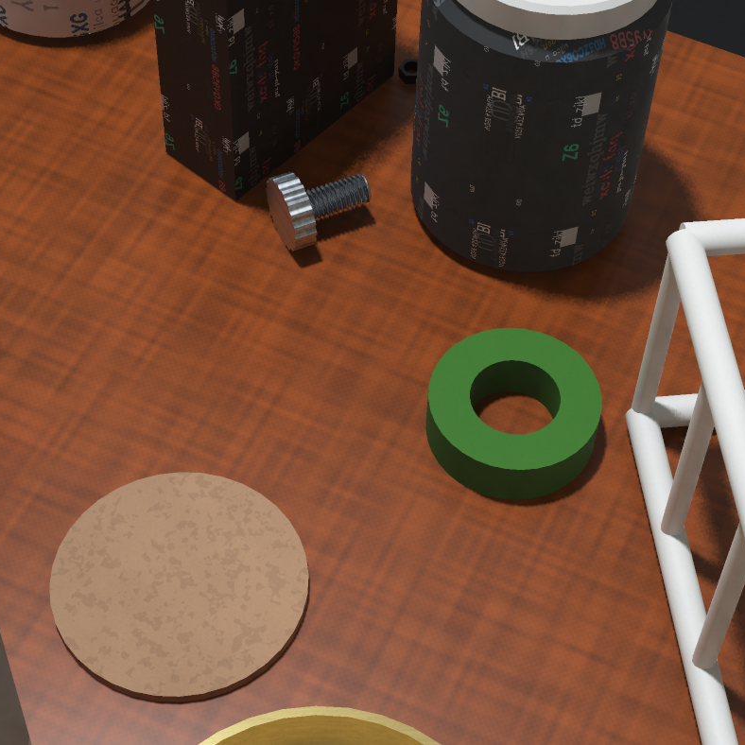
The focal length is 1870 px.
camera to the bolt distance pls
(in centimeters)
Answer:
I'd say 69.5 cm.
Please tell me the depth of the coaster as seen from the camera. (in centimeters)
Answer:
The coaster sits about 62.1 cm away.
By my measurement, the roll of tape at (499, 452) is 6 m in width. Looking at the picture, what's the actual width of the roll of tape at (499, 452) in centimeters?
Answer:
It looks closer to 6 cm, so I'd double-check that 6 m.
